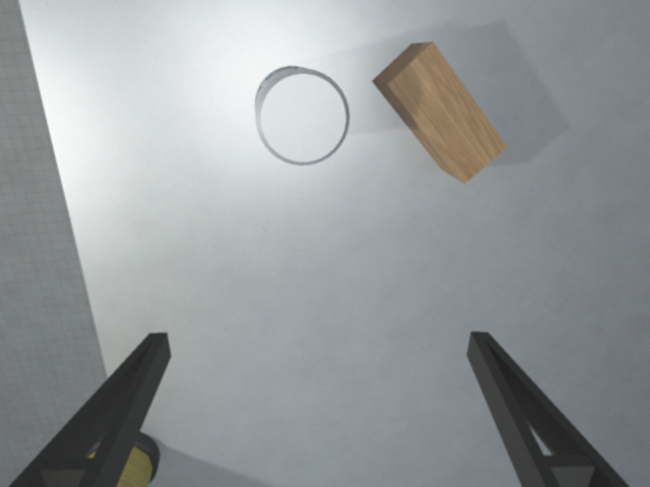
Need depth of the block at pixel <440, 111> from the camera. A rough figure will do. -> 43 centimetres
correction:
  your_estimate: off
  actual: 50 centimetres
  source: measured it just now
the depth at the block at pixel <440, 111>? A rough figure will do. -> 50 centimetres
